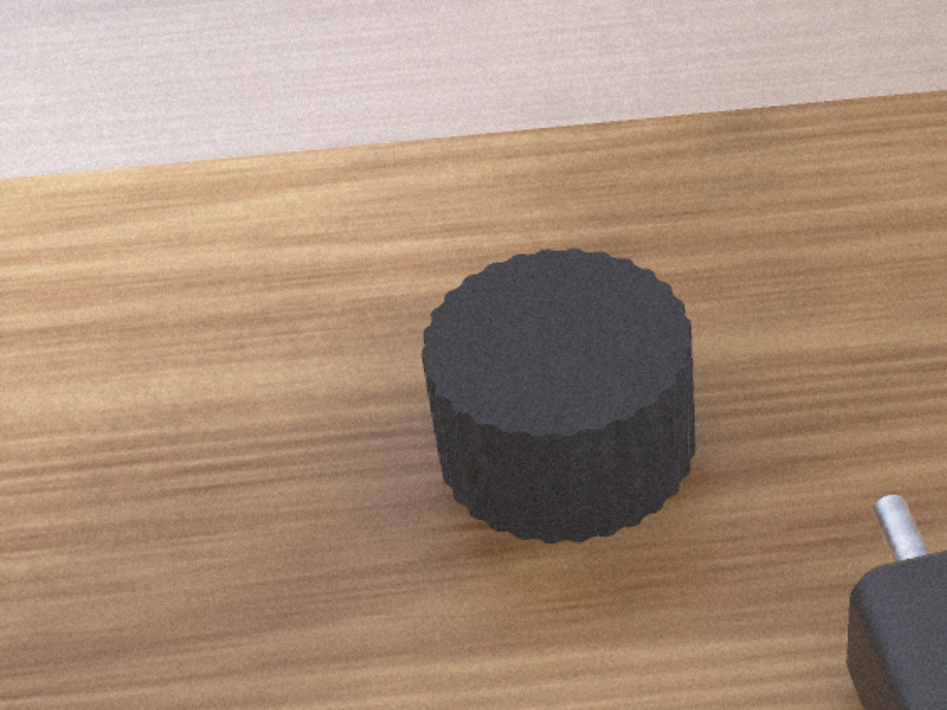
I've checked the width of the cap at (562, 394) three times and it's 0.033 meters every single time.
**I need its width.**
0.033 meters

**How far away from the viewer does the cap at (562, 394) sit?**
0.248 meters

